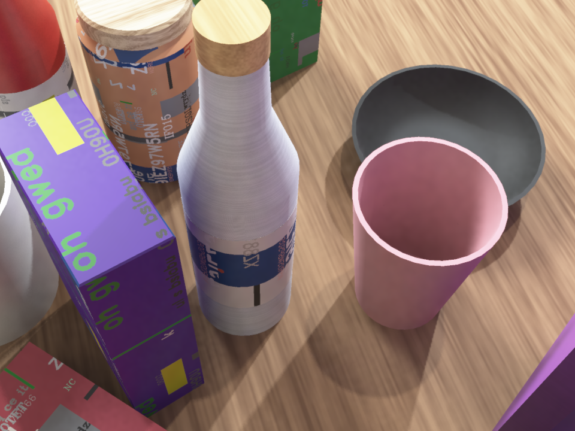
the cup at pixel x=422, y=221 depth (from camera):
45.5 centimetres
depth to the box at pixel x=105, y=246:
28.7 centimetres
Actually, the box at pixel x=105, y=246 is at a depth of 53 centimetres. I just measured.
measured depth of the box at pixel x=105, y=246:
53 centimetres
